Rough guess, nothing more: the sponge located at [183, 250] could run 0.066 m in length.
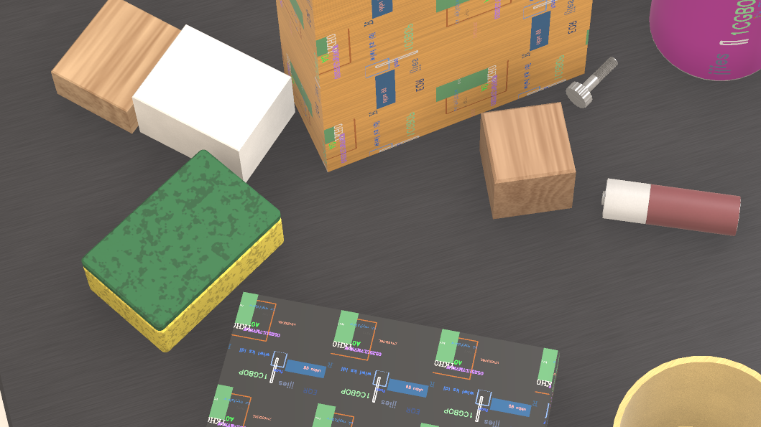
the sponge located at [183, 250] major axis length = 0.092 m
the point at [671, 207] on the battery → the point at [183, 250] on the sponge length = 0.25 m
